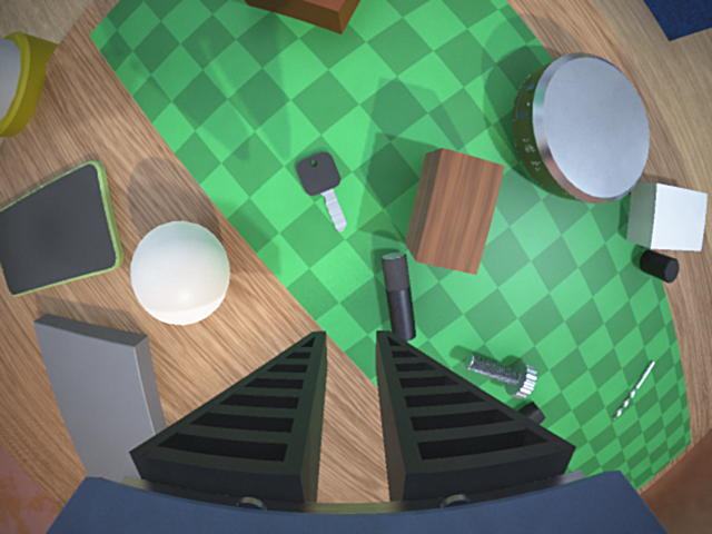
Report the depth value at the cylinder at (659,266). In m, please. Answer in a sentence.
The z-distance from the camera to the cylinder at (659,266) is 0.177 metres.
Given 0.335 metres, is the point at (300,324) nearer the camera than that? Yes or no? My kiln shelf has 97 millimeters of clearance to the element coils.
Yes
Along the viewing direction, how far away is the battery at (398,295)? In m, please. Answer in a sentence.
The battery at (398,295) is at a depth of 0.192 metres.
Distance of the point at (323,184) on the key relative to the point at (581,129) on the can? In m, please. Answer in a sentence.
As the crow flies, the point at (581,129) on the can to the point at (323,184) on the key is 0.142 metres.
